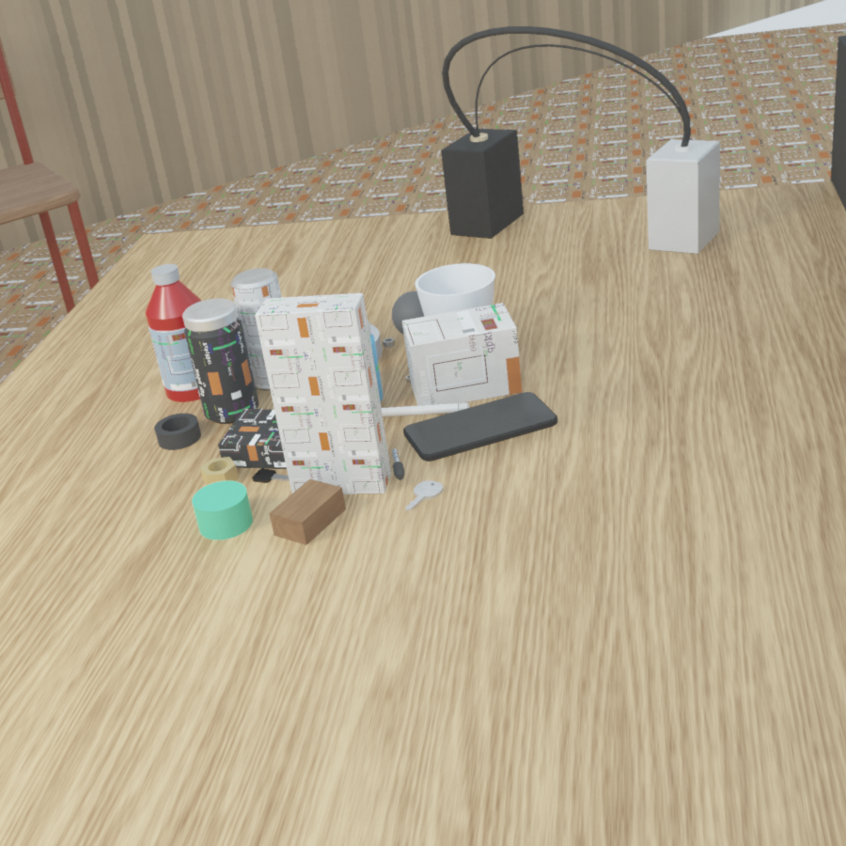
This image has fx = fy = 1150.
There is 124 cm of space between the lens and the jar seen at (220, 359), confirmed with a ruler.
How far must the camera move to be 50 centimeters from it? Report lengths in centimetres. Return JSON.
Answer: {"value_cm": 74}
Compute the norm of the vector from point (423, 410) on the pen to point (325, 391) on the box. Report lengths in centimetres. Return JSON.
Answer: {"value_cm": 19.3}
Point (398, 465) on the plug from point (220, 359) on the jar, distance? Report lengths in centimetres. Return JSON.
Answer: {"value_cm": 24.2}
